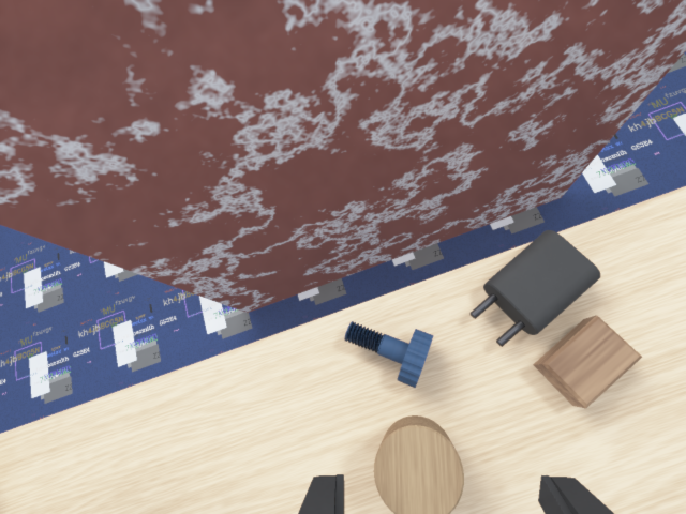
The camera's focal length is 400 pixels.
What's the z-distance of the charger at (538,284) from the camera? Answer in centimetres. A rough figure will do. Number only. 20
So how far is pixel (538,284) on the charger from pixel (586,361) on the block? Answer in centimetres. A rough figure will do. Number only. 4
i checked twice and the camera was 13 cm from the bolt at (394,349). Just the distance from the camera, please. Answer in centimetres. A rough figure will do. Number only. 13
